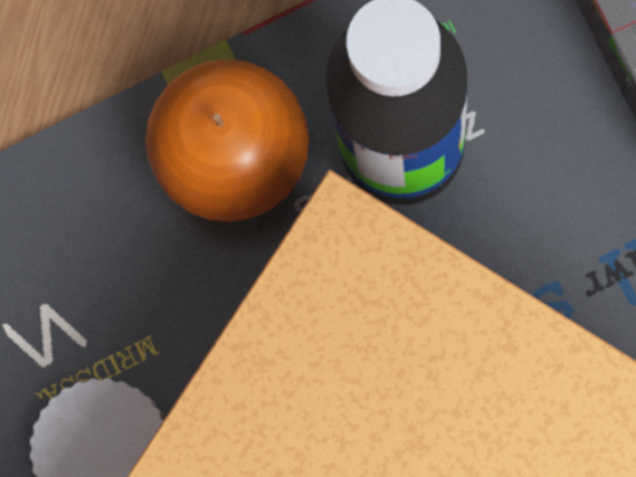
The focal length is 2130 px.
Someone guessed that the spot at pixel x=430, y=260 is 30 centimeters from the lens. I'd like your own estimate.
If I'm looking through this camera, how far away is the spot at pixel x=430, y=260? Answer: 73.8 centimeters.
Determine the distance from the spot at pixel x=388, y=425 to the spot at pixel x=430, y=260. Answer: 5.9 centimeters.
